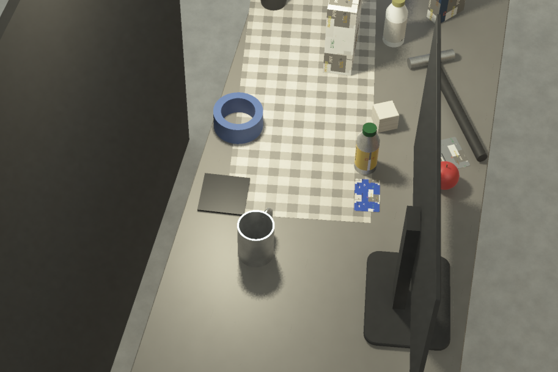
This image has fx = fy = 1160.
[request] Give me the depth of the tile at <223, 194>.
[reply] Seen from the camera, the tile at <223, 194> lies at a depth of 8.1 feet.
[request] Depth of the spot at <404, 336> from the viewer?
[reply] The spot at <404, 336> has a depth from the camera of 7.4 feet.
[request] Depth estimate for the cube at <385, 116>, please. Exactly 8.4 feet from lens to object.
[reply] The cube at <385, 116> is at a depth of 8.4 feet.
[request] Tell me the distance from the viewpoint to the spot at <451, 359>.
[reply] The spot at <451, 359> is at a depth of 7.4 feet.
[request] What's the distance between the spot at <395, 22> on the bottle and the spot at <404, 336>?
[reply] A straight line from the spot at <395, 22> on the bottle to the spot at <404, 336> would be 2.6 feet long.
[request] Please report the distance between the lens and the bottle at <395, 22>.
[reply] In camera coordinates, the bottle at <395, 22> has a depth of 8.8 feet.
